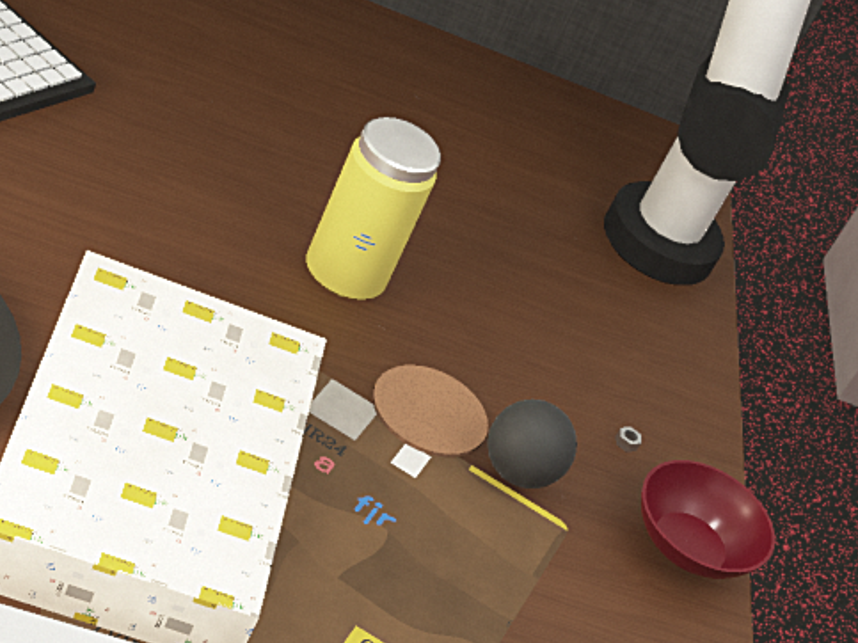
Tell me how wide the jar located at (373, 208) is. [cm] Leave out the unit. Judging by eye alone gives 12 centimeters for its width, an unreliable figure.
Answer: 7
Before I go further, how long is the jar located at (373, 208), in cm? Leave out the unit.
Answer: 15
